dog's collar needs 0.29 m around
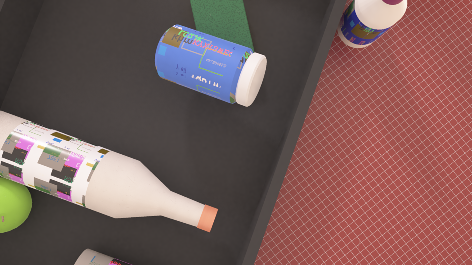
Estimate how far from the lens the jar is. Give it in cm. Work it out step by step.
Real size ≈ 6.4 cm
Edge pixels: (200, 91), (218, 38)
Apparent size = sqrt((218 - 200)^2 + (91 - 38)^2) = 56 px
Focal length ≈ 390 px
Distance = focal length * real size / apparent size = 390 * 6.4 / 56 = 44.6 cm
